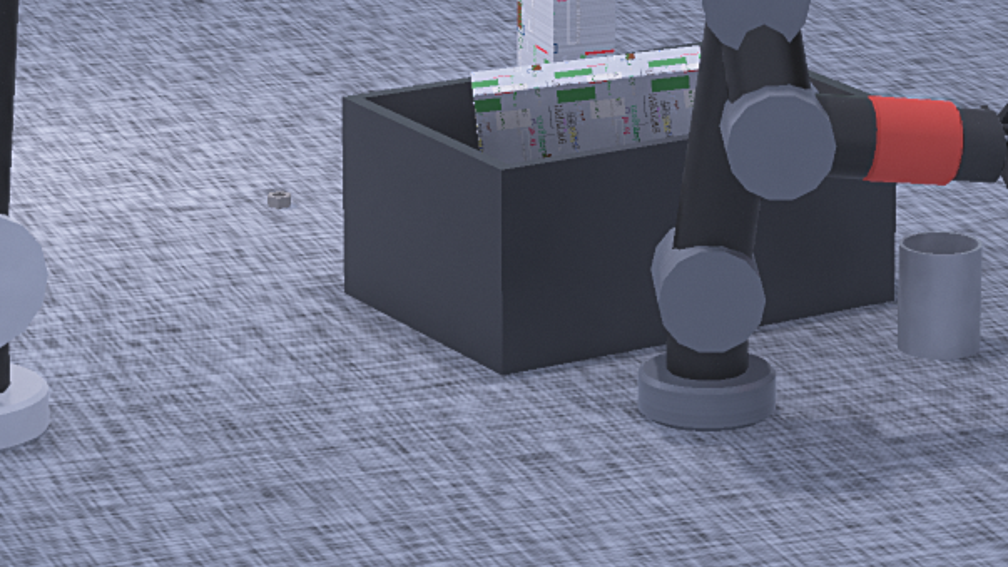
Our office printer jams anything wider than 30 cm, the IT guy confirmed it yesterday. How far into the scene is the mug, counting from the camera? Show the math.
Physical size ≈ 6.6 cm
Opposite edges: (898, 295), (980, 295)
Size in pixels = 980 − 898 = 82 px
Focal length ≈ 4920 px
Depth = focal length × physical size / size in pixels = 4920 × 6.6 / 82 = 396.0 cm
